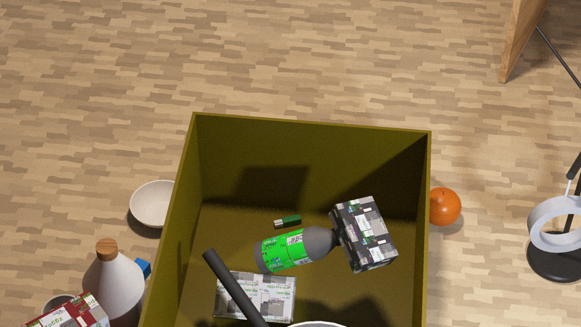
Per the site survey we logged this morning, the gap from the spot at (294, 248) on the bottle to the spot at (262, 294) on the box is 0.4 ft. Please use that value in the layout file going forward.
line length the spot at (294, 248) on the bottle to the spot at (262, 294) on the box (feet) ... 0.4
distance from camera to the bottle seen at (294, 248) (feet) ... 6.8
